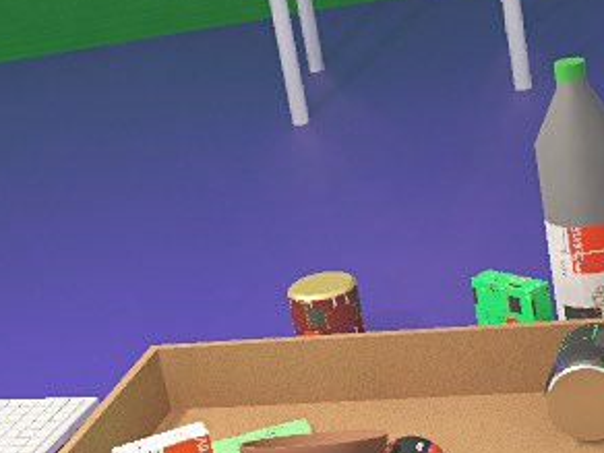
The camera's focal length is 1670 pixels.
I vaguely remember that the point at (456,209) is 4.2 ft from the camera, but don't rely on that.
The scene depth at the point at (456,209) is 7.4 ft.
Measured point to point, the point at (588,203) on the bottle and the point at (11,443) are 2.1 ft apart.
